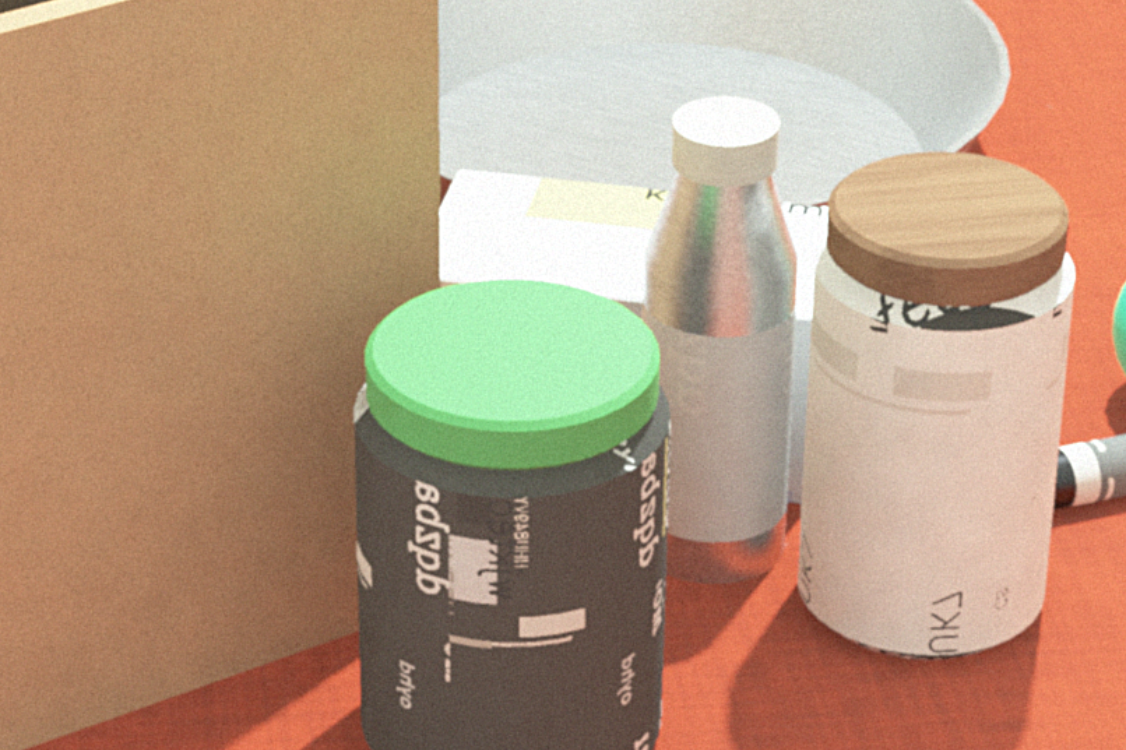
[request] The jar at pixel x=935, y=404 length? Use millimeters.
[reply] 144 mm
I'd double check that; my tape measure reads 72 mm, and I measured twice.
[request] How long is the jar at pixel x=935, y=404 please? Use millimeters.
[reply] 72 mm
